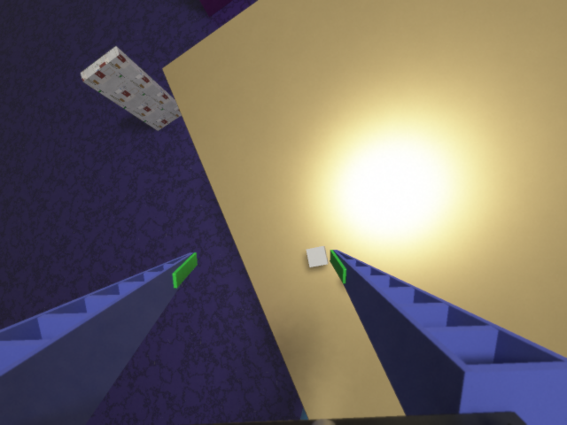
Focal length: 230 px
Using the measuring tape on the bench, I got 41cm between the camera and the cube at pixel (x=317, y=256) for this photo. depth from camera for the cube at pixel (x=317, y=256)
41cm

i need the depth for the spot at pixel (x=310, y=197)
46.5cm

